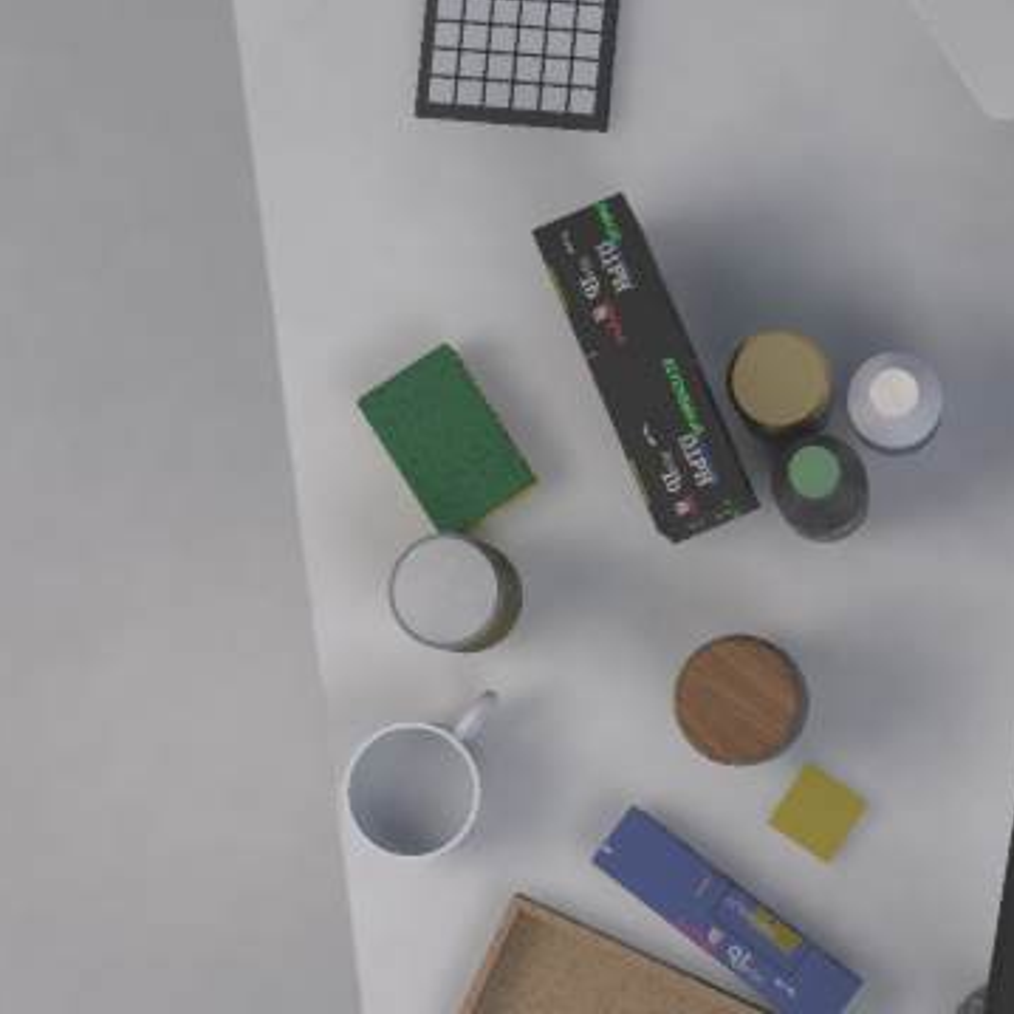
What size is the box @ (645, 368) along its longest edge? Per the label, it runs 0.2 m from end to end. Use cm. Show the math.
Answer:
True size ≈ 20.0 cm, as given
So the length is 20.0 cm.
